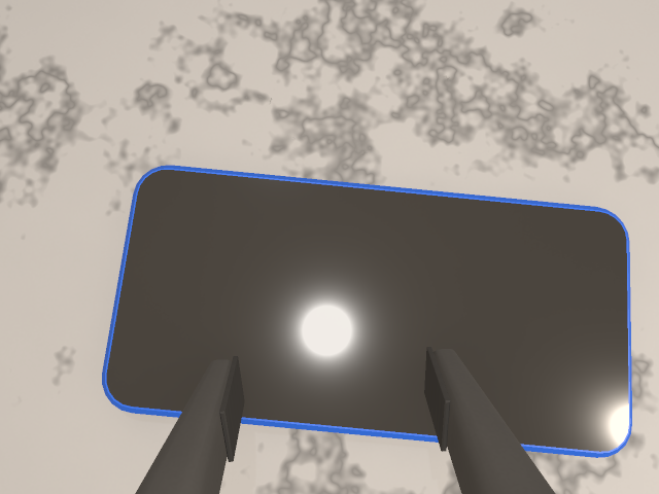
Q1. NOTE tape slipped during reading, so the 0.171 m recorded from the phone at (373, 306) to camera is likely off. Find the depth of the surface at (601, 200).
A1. 0.155 m.

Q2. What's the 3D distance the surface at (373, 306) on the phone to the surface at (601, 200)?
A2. 0.082 m.

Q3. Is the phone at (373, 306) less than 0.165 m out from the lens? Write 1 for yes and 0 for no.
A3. 1

